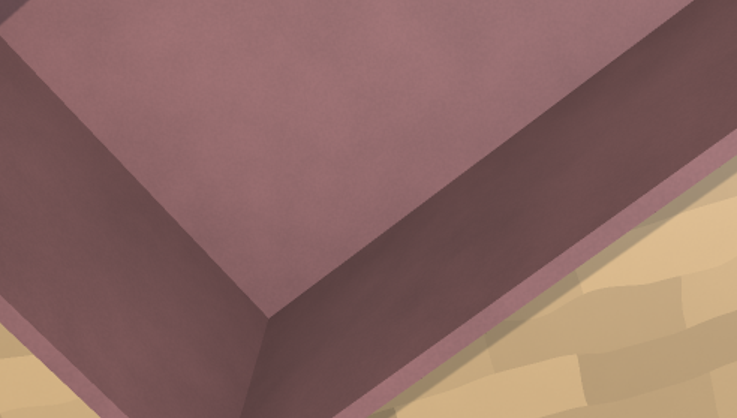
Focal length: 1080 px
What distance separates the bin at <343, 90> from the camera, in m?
0.288 metres
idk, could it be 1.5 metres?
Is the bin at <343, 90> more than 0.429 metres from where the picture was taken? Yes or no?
no
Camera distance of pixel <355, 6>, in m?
0.28 metres
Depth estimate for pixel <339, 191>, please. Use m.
0.298 metres
